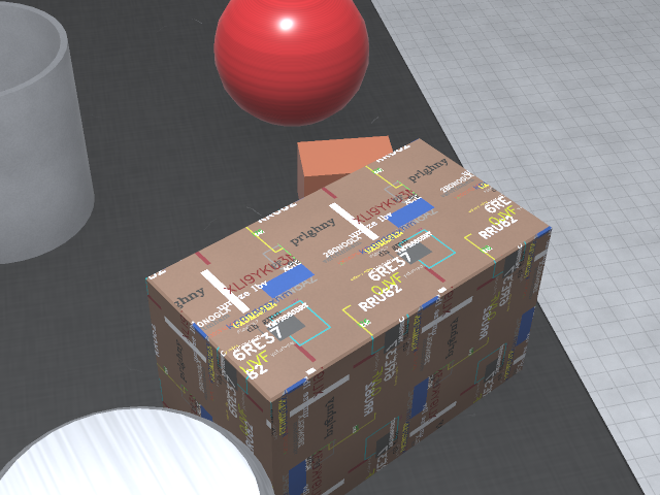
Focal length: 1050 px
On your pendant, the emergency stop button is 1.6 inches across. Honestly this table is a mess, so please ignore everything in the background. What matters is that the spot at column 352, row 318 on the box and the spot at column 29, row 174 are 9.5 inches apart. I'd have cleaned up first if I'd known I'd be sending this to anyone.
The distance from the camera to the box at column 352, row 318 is 17.9 inches.
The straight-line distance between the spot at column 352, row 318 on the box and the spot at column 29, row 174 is 9.5 inches.
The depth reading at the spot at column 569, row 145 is 98.3 inches.
